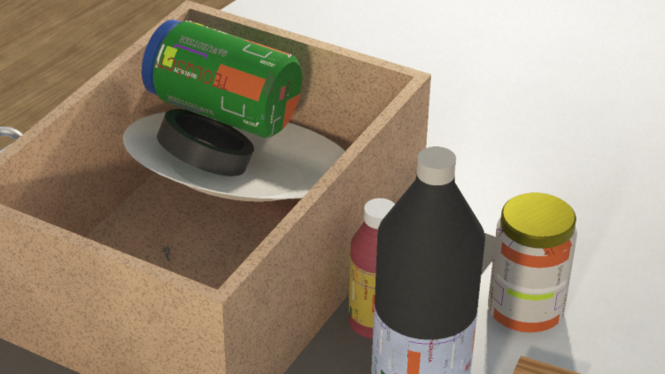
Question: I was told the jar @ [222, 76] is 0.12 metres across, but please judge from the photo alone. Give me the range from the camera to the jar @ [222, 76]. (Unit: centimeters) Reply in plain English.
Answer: Somewhere near 144 cm.

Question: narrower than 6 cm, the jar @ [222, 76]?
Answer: Nope

